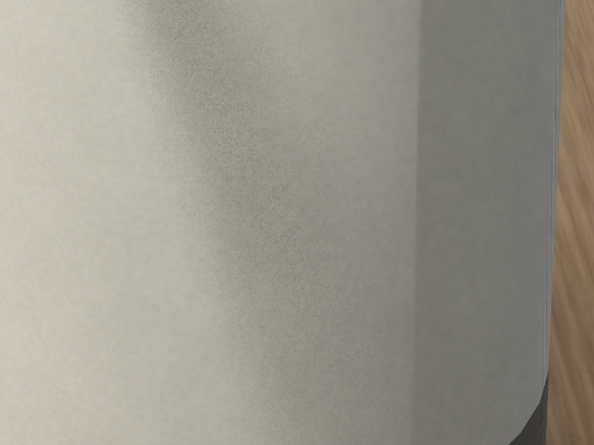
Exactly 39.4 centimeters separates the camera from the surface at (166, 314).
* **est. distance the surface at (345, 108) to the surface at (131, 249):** 3.1 centimeters
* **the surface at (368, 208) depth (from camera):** 39.1 centimeters
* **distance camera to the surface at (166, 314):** 39.4 centimeters
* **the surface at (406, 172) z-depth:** 39.1 centimeters
